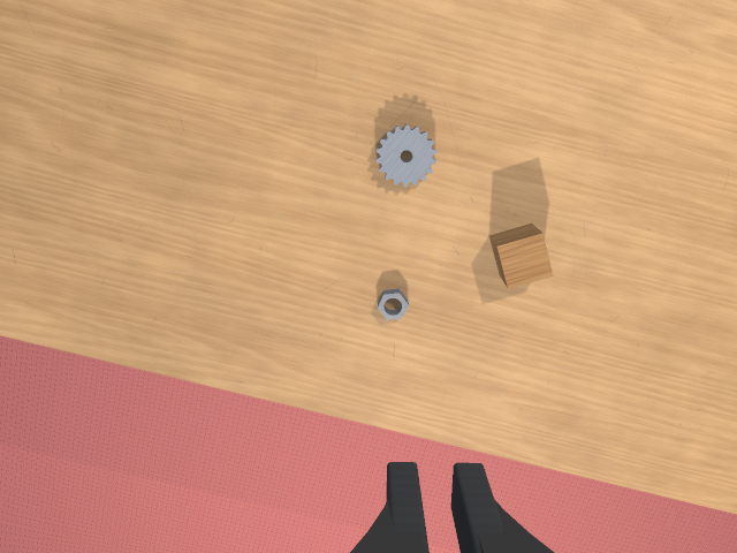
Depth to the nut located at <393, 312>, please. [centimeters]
42 centimetres
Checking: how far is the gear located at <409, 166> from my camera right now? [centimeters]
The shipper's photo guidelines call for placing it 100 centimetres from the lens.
38.2 centimetres
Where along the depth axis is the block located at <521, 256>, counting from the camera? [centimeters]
38 centimetres
